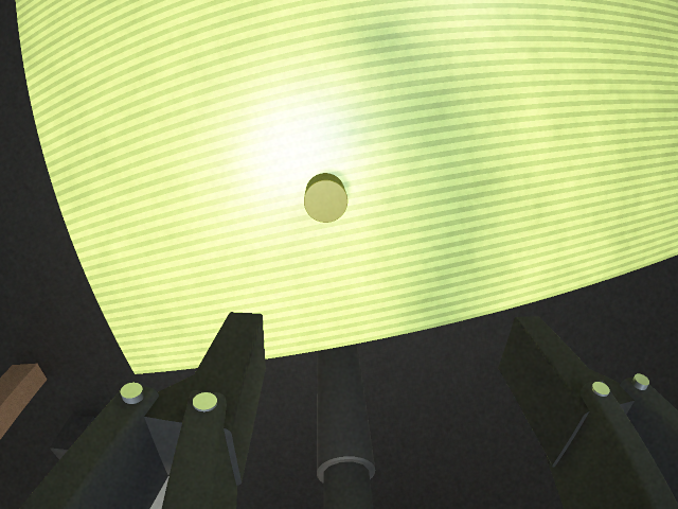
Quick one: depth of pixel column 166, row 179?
around 339mm
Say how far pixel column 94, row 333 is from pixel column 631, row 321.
around 2172mm
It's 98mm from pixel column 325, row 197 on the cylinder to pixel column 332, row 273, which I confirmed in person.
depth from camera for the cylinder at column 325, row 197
around 319mm
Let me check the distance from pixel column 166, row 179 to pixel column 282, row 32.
around 185mm
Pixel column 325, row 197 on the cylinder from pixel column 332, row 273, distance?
98mm
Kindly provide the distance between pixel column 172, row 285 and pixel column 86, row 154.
around 178mm
